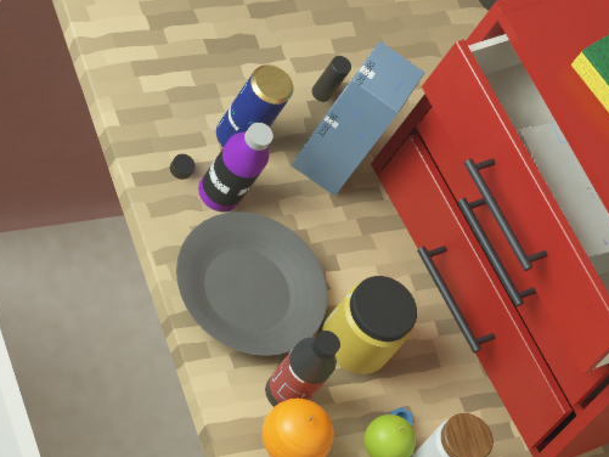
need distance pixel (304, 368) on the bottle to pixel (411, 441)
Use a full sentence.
Measured point to point, pixel (304, 368) on the bottle and pixel (411, 441) are 0.16 m apart.
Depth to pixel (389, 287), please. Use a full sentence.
Seen from the camera, pixel (389, 287) lies at a depth of 3.83 m.
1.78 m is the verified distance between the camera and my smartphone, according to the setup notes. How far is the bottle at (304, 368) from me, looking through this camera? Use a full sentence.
In camera coordinates, the bottle at (304, 368) has a depth of 3.74 m.
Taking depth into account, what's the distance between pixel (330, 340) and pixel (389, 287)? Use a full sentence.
The segment joining pixel (330, 340) and pixel (389, 287) has a length of 0.14 m.
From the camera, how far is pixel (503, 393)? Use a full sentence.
Pixel (503, 393) sits 3.9 m from the camera.
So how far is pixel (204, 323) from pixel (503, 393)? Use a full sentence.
Measured point to point, pixel (204, 323) and pixel (503, 393) are 0.37 m apart.
